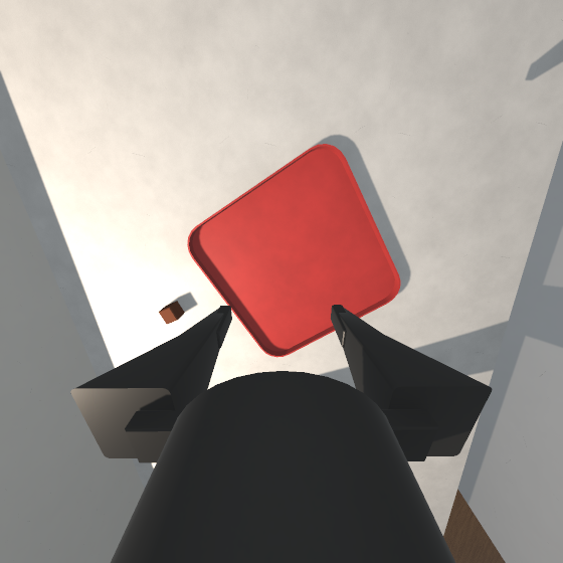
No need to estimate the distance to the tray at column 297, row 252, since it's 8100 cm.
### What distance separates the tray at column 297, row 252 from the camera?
Roughly 32.8 cm. The 8100 cm figure must have the wrong number or unit.

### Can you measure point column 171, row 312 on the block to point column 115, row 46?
33.8 cm

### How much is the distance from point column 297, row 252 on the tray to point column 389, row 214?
14.8 cm

